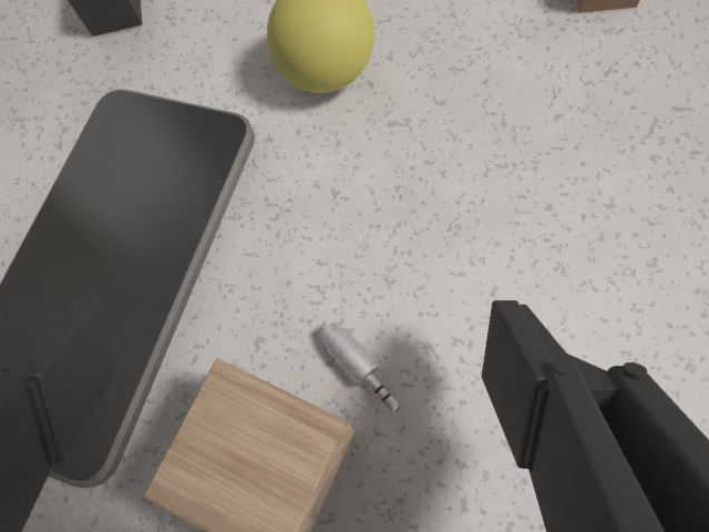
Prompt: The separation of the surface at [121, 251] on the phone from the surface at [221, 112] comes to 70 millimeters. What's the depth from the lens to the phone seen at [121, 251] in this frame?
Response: The phone seen at [121, 251] has a depth from the camera of 204 millimeters.

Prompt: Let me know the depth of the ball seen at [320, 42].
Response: The depth of the ball seen at [320, 42] is 199 millimeters.

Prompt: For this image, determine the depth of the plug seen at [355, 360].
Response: The range from the camera to the plug seen at [355, 360] is 183 millimeters.

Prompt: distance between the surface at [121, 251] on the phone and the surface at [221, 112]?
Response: The vector from the surface at [121, 251] on the phone to the surface at [221, 112] has a length of 70 millimeters.

